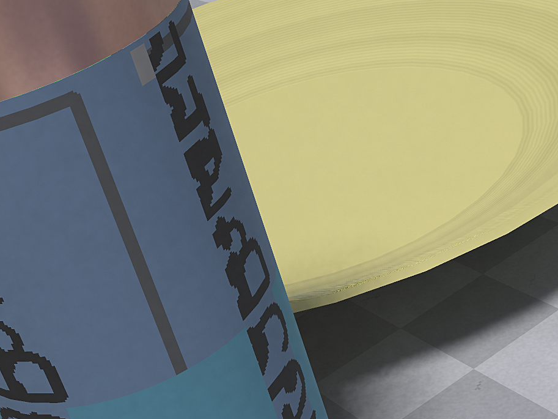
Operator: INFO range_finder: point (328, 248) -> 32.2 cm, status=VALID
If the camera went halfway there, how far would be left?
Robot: 16.1 cm.
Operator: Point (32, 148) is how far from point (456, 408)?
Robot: Approximately 11.9 cm.
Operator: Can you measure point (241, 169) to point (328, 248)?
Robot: Approximately 11.6 cm.
